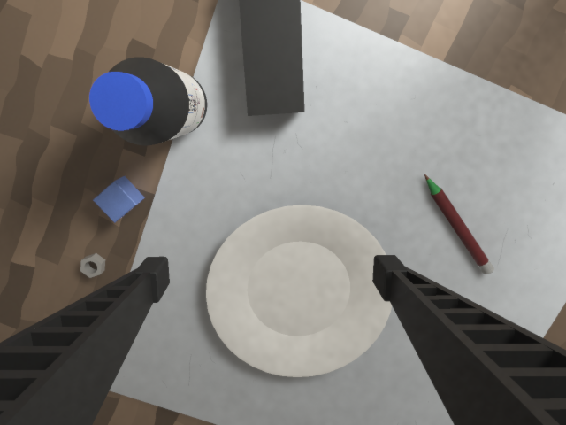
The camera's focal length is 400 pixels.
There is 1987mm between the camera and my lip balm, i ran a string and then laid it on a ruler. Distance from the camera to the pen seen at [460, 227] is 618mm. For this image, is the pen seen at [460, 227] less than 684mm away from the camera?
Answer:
Yes.
